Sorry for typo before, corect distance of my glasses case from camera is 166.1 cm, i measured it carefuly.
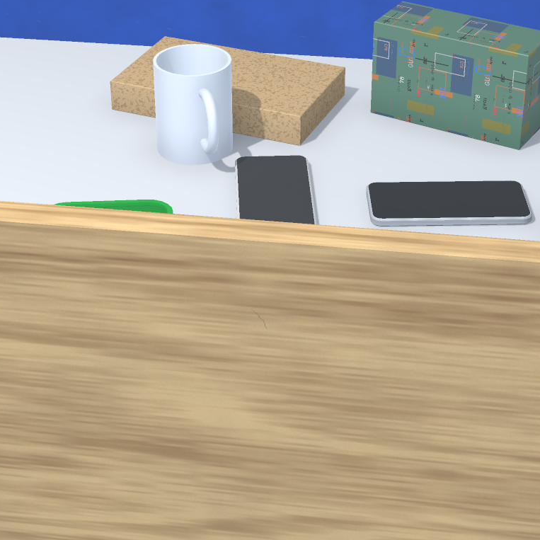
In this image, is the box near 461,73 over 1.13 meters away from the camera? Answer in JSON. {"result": true}
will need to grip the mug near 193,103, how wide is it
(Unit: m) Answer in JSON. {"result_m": 0.07}
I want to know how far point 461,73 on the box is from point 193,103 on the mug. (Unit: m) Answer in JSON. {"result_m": 0.27}
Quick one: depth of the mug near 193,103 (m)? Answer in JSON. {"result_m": 1.41}
